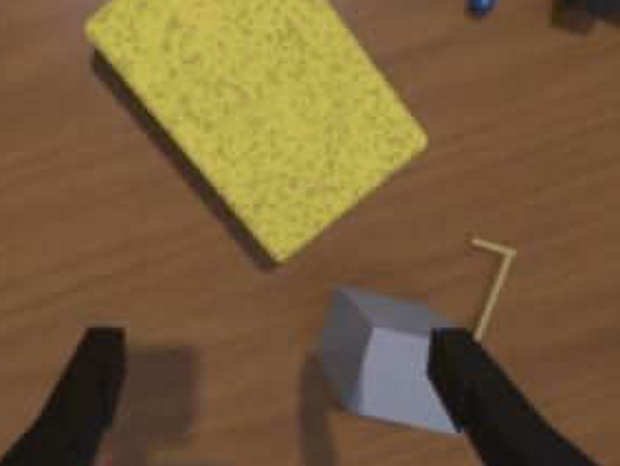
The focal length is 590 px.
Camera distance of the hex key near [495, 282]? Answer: 256 millimeters
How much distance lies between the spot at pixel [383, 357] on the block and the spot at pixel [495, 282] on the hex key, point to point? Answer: 76 millimeters
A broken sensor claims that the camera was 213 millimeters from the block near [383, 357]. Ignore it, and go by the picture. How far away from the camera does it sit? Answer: 204 millimeters
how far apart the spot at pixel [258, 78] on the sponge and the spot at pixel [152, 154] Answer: 54 millimeters
